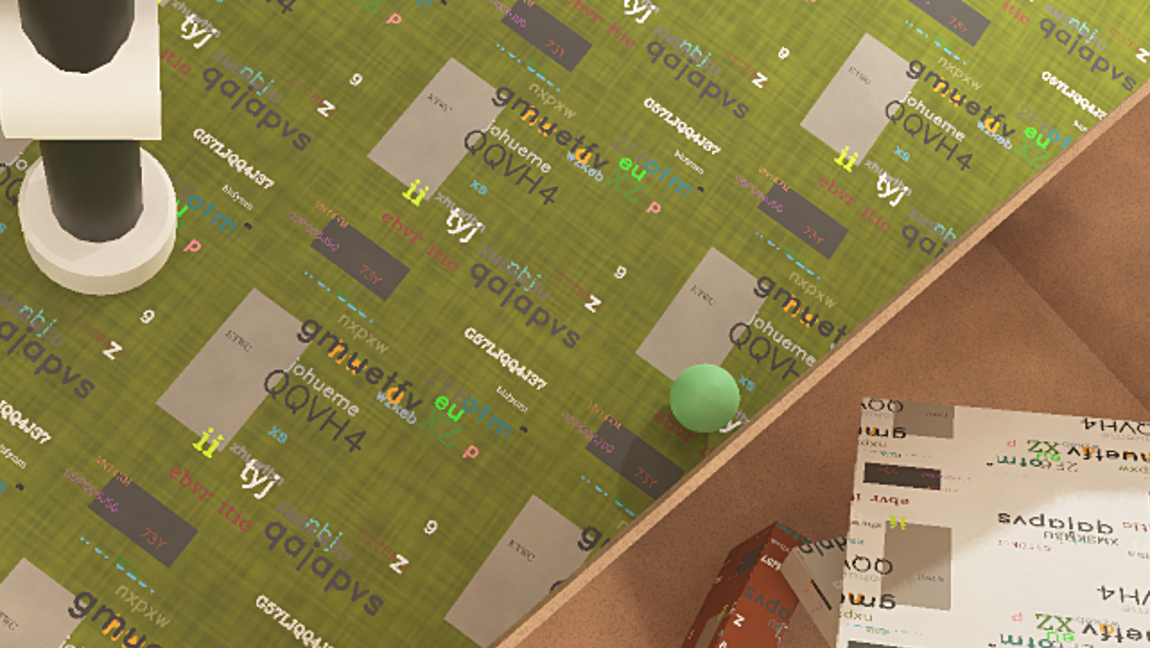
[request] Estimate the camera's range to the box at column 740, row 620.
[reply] Approx. 76.5 centimetres.
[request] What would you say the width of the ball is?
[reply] Approx. 3.8 centimetres.
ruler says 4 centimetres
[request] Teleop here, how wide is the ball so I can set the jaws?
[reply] 4 centimetres.
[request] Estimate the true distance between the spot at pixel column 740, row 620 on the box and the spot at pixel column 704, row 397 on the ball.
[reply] Approx. 14.4 centimetres.
